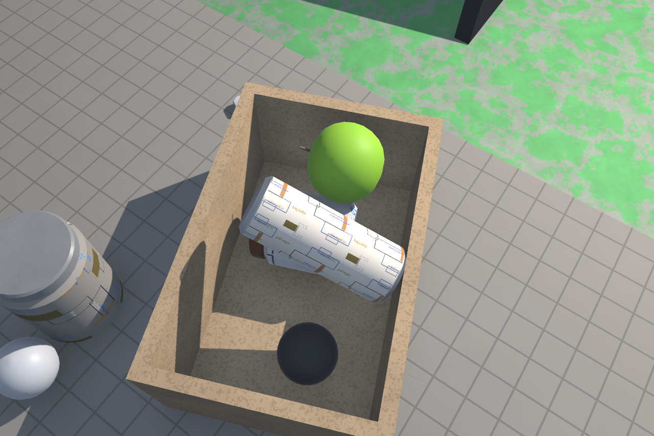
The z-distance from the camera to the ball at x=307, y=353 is 47 centimetres.
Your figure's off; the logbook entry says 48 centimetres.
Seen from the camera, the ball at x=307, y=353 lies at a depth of 48 centimetres.
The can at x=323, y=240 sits 43 centimetres from the camera.
